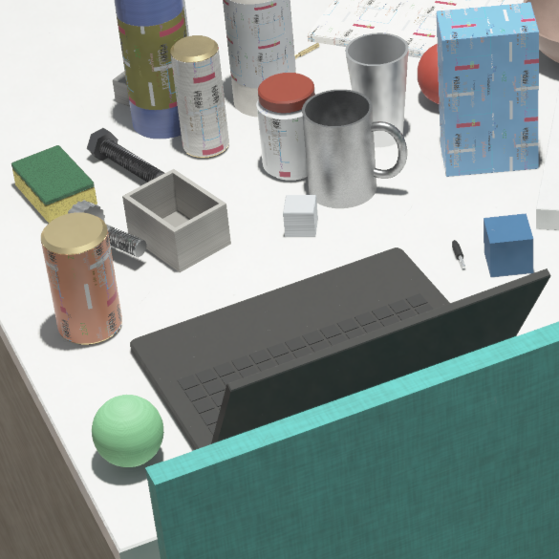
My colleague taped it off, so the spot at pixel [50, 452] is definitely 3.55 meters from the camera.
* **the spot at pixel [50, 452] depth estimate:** 3.55 meters
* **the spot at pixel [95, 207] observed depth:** 2.55 meters
